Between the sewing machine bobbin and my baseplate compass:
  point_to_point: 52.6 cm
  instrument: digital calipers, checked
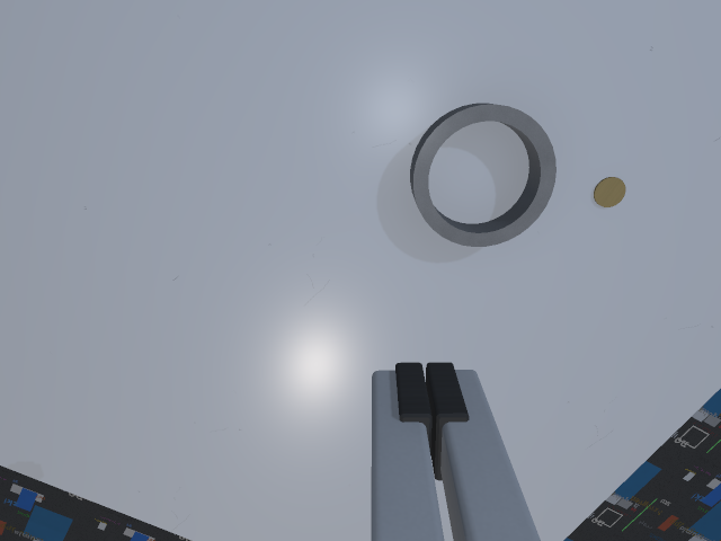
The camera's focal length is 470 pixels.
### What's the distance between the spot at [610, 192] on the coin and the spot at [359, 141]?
18.7 cm

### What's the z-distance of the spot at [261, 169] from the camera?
34 cm

